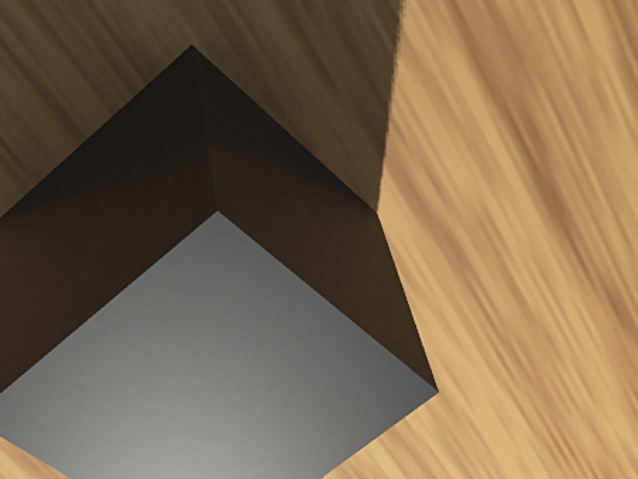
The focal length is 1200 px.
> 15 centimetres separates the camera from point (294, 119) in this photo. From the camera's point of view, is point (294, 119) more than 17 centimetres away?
No
